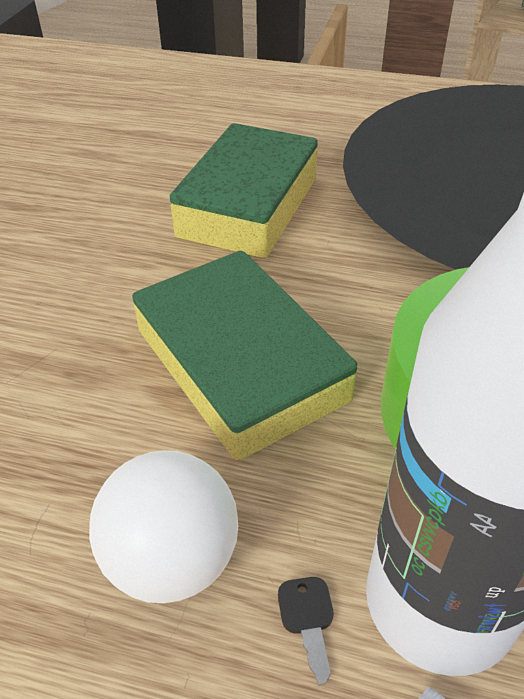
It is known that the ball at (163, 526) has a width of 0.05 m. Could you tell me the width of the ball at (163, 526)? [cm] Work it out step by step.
Real size = 5.0 cm (given)
There's nothing to calculate: the width is 5.0 cm.
